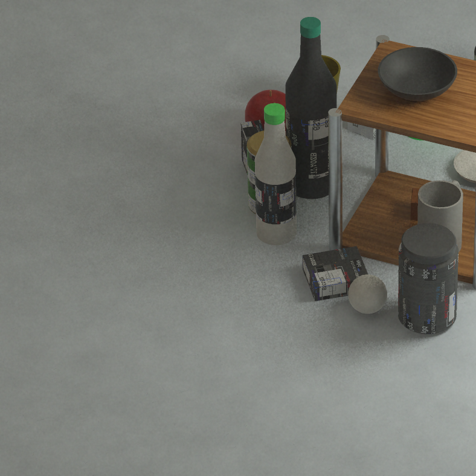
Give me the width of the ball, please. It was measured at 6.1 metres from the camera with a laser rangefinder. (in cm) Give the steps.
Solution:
Depth = 610.0 cm, as given
Opposite edges: (351, 304), (383, 283)
Span in the image = sqrt((383 - 351)^2 + (304 - 283)^2) = 38 px
Focal length ≈ 3300 px
Real span = depth * span in the image / focal length = 610.0 * 38 / 3300 = 7.0 cm
